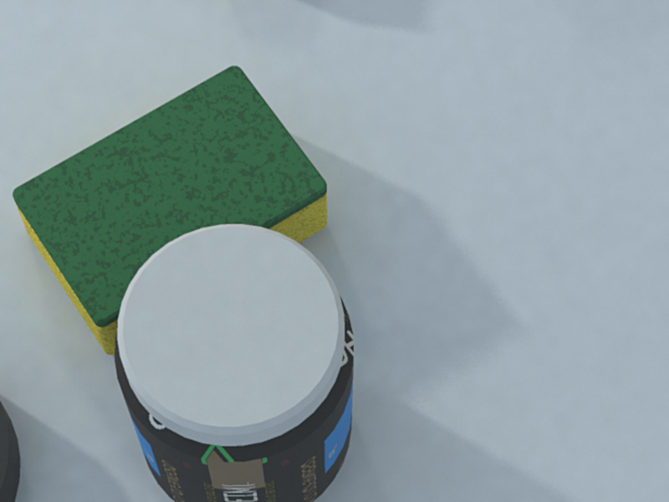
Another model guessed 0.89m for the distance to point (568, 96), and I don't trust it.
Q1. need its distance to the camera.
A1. Approximately 0.672m.

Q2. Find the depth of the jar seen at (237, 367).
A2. Looks like 0.511m.

